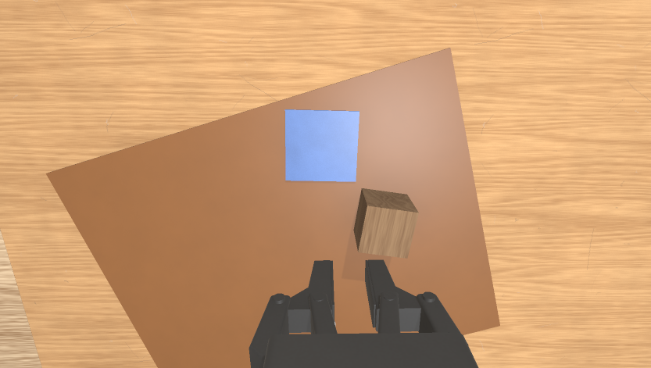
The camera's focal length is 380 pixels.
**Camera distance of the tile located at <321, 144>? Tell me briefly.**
Estimated at 346 millimetres.

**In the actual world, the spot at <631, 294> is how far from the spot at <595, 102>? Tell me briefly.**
That's roughly 224 millimetres.

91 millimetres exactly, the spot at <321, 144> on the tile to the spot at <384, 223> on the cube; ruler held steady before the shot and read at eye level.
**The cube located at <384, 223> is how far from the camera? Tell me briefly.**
Depth: 325 millimetres.

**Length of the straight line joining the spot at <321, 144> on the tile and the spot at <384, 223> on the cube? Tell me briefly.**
I get 91 millimetres.

